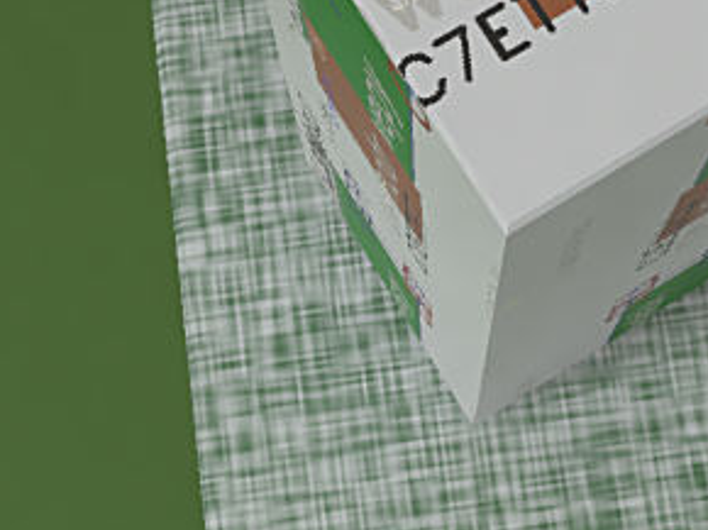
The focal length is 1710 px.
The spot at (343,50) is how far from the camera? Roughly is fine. Around 22 centimeters
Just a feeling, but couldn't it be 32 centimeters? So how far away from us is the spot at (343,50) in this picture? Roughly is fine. Around 22 centimeters
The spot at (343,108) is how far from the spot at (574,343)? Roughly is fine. Around 8 centimeters
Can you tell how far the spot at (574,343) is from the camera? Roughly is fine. Around 32 centimeters
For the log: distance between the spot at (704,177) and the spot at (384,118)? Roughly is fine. Around 4 centimeters
